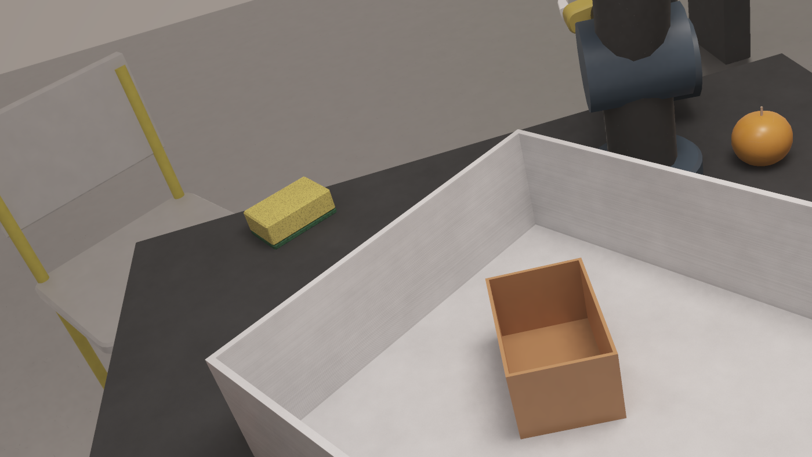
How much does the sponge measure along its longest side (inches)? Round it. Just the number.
4
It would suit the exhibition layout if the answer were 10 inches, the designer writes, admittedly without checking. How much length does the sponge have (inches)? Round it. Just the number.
4
